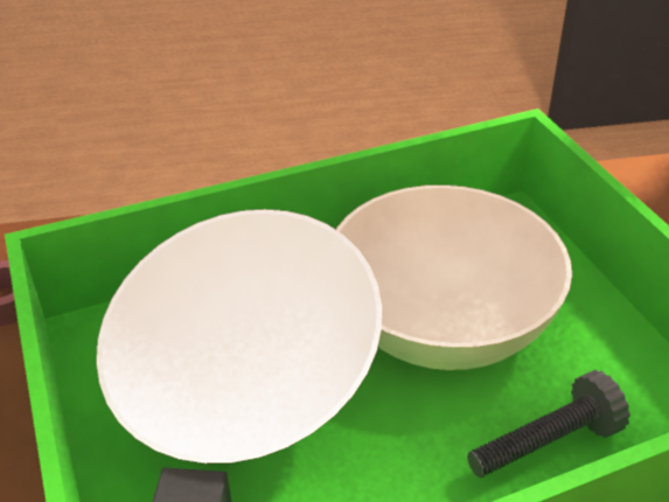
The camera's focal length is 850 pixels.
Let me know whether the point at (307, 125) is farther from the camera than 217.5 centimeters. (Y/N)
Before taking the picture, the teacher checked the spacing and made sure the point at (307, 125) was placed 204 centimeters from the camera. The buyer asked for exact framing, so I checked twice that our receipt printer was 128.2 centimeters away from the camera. N.
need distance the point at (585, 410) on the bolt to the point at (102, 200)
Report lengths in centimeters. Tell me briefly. It comes to 154.2 centimeters.
